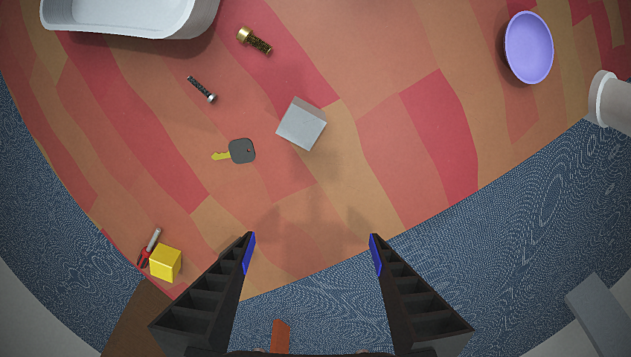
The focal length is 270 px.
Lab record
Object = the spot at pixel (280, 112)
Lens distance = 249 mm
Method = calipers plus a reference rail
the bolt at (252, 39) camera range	207 mm
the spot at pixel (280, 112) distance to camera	249 mm
